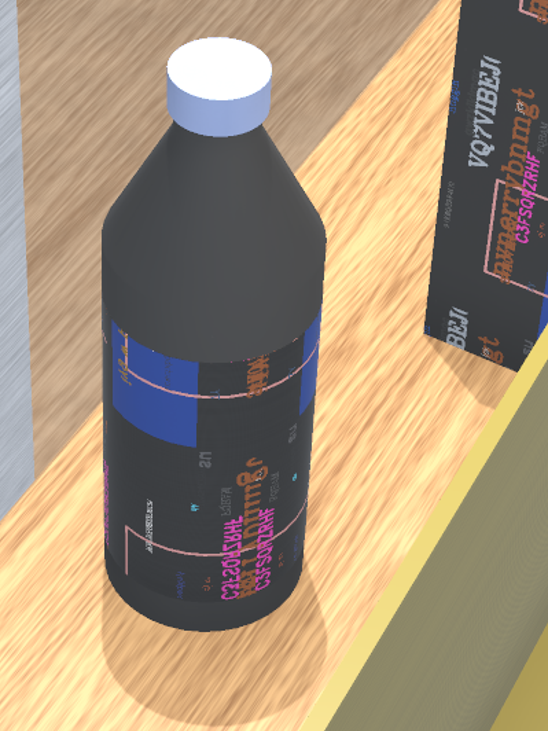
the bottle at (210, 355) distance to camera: 29 in
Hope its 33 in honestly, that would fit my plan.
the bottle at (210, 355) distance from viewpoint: 29 in
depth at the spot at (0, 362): 55 in
